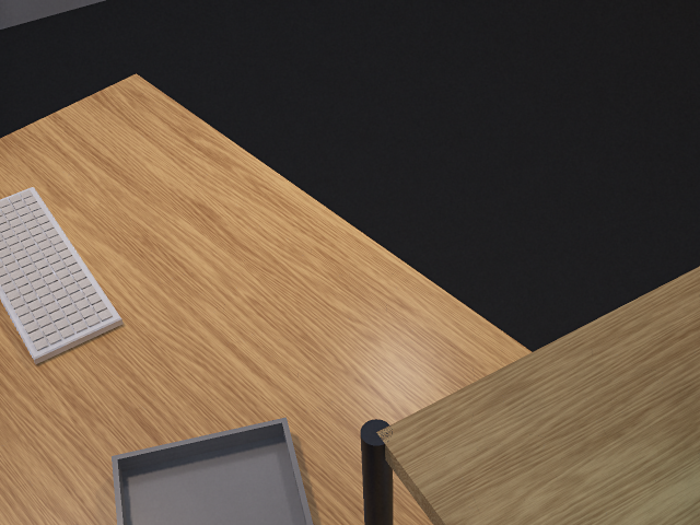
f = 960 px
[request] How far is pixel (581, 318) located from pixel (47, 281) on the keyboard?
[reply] Approx. 1491 millimeters
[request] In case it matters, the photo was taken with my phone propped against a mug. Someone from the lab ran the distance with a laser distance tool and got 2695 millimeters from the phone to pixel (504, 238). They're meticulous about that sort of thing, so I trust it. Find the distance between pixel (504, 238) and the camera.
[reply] 2695 millimeters
